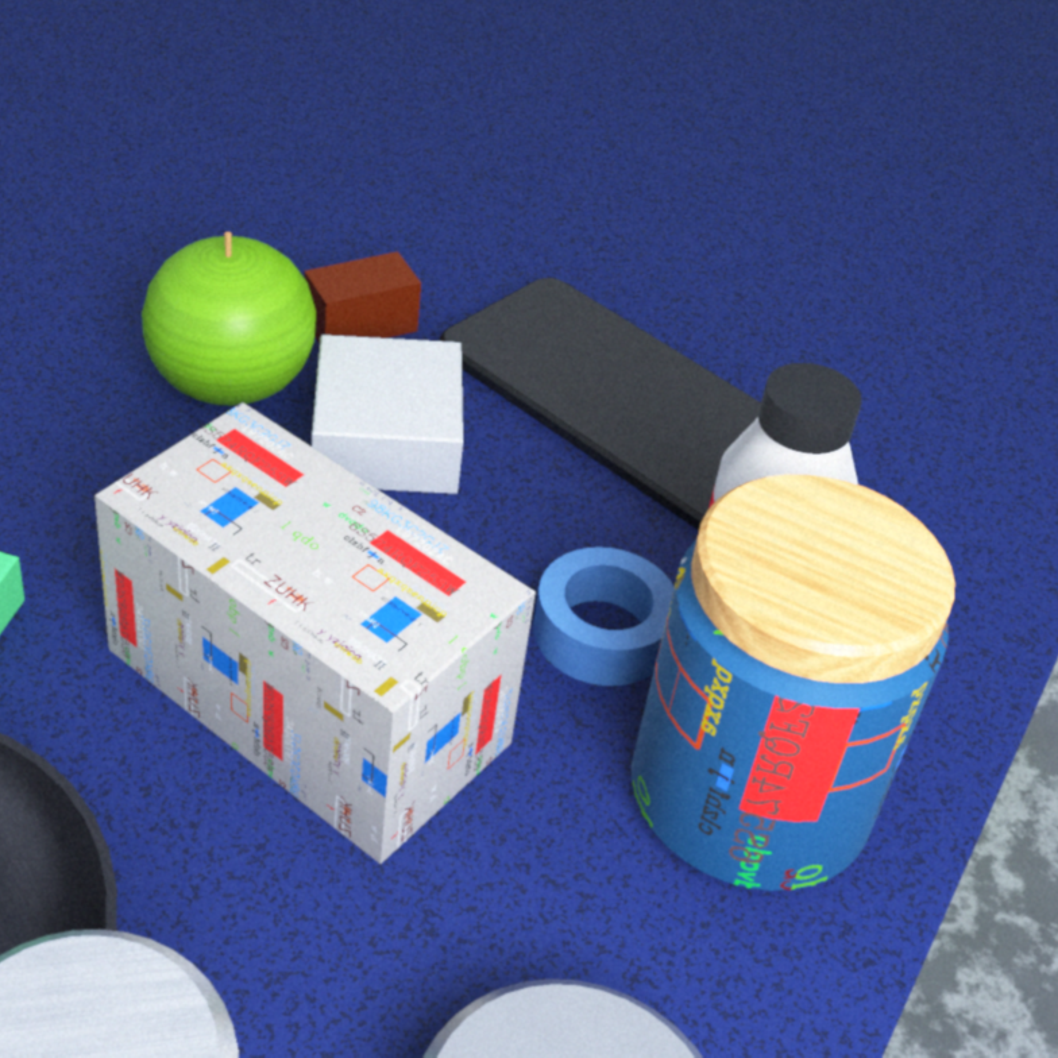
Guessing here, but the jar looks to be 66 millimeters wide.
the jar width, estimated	76 millimeters
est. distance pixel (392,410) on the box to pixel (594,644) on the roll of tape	131 millimeters
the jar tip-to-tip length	130 millimeters
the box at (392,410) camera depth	636 millimeters
